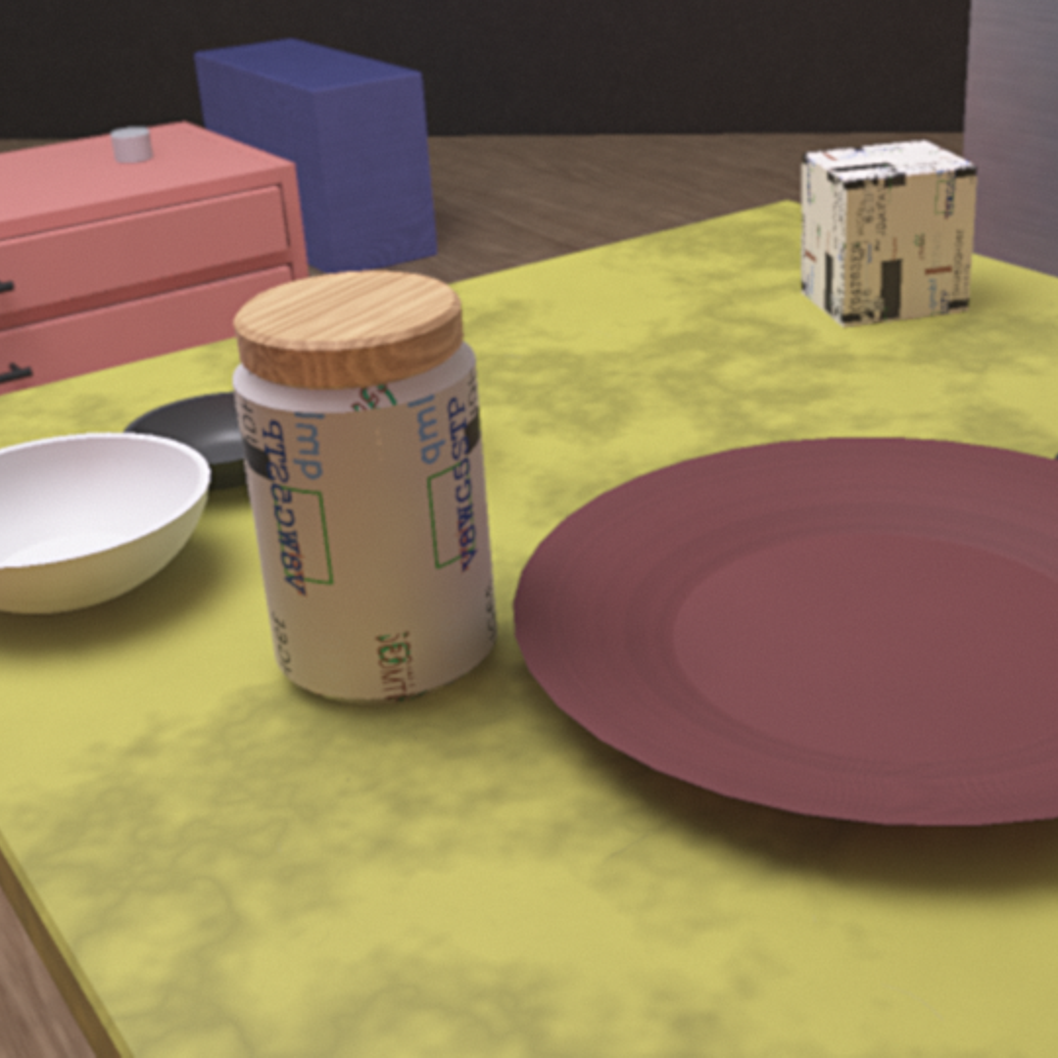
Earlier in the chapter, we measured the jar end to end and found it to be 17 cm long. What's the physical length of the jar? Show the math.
Real span ≈ 17.0 cm (given)
No estimate is needed, so the answer is 17.0 cm.
